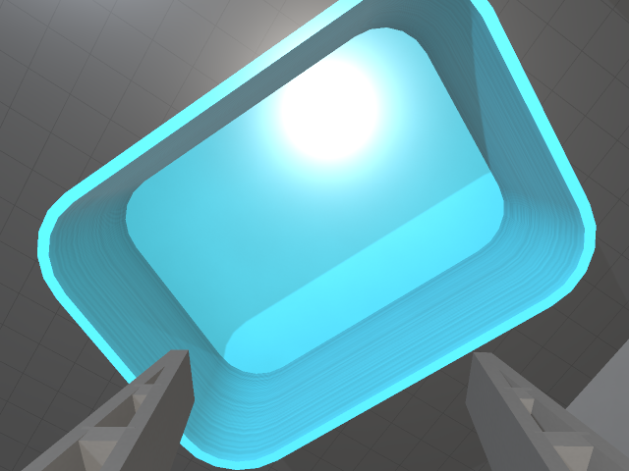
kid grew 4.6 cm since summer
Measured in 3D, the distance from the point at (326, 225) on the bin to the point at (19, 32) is 20.1 cm.
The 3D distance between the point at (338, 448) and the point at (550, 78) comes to 27.3 cm.
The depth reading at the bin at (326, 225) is 25.6 cm.
